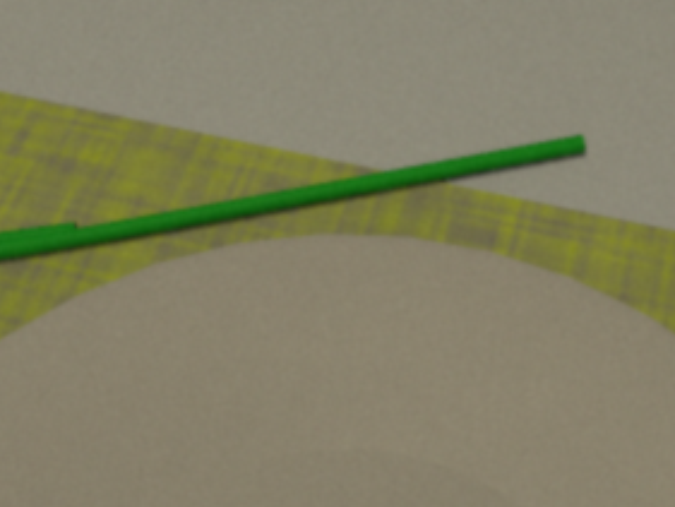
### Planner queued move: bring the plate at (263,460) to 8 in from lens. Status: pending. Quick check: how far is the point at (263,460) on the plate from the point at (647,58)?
~7 in.

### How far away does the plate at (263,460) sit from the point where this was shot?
~10 in.

